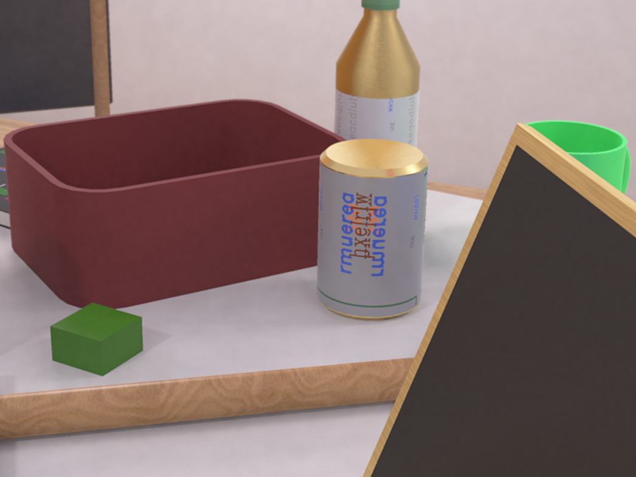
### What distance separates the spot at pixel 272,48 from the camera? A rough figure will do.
358 cm

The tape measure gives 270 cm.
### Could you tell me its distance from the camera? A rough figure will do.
270 cm

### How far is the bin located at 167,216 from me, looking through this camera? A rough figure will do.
65 cm

